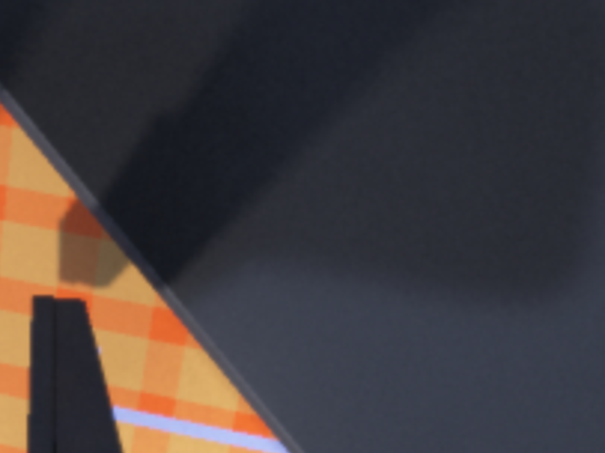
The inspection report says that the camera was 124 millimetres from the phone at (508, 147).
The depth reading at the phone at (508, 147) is 124 millimetres.
